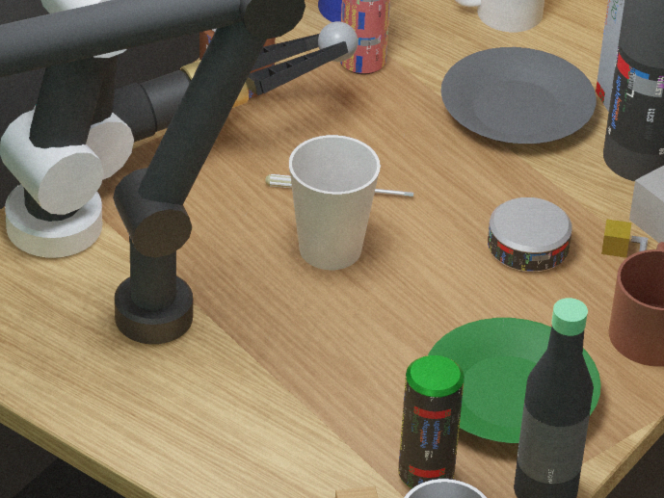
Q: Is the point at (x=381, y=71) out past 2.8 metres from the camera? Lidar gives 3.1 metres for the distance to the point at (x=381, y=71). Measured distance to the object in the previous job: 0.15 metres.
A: yes
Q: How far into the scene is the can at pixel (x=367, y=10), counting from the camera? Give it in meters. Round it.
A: about 3 metres
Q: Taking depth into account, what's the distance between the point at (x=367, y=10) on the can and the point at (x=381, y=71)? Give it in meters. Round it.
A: about 0.1 metres
